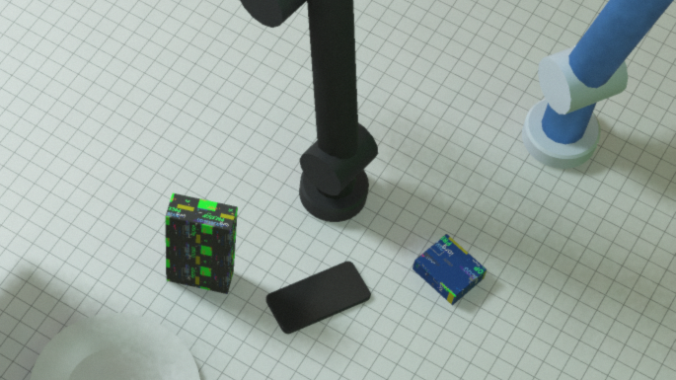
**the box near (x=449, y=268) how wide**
0.09 m.

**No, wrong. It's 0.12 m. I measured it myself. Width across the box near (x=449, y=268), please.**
0.12 m.

